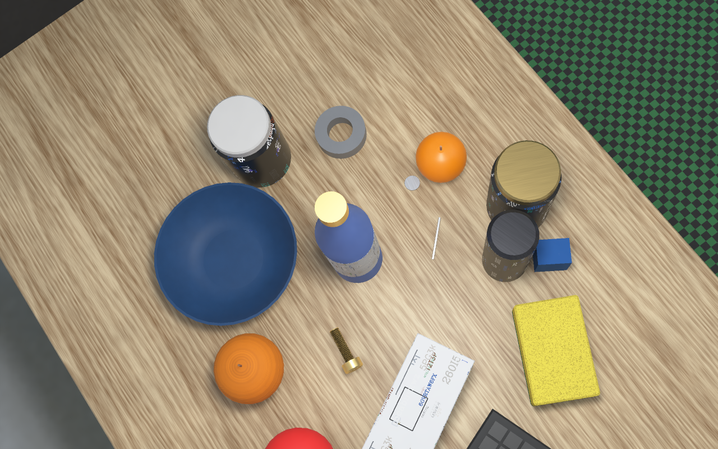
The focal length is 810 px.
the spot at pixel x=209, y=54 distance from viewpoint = 1.064 m
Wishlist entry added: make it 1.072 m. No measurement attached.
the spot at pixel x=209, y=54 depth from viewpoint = 1.064 m
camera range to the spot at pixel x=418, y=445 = 0.848 m
